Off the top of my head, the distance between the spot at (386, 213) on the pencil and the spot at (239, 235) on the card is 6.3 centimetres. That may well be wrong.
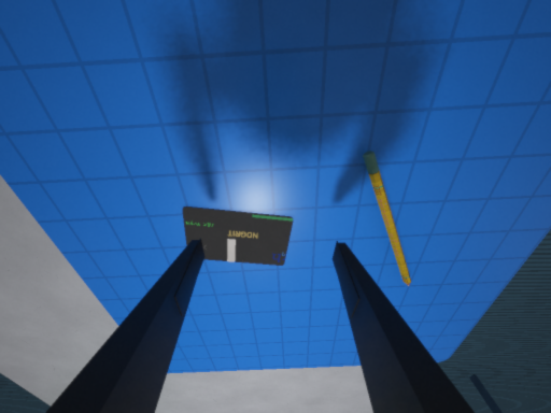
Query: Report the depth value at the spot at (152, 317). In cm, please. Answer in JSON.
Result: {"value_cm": 7.6}
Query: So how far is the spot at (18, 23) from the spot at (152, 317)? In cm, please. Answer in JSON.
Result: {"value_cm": 15.7}
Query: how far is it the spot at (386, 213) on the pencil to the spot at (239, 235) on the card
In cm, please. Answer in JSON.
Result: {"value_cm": 11.6}
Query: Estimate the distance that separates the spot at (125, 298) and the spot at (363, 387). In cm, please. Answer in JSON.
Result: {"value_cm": 38}
